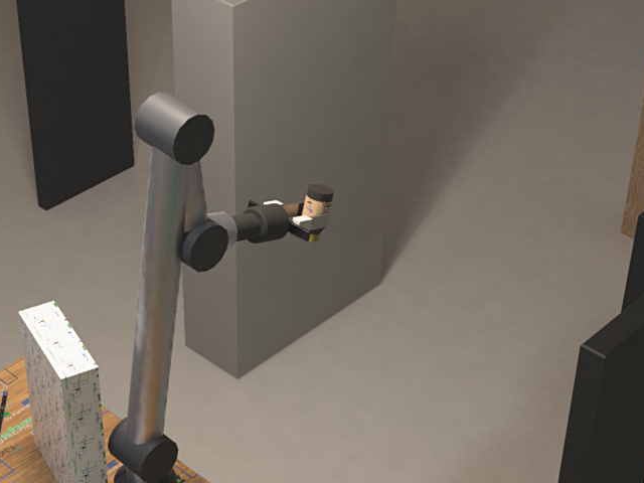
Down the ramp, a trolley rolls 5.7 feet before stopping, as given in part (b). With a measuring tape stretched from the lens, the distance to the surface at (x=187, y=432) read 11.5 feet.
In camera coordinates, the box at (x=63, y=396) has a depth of 7.3 feet.
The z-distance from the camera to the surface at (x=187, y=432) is 11.5 feet.
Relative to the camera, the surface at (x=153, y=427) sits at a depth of 7.5 feet.
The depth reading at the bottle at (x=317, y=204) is 7.8 feet.
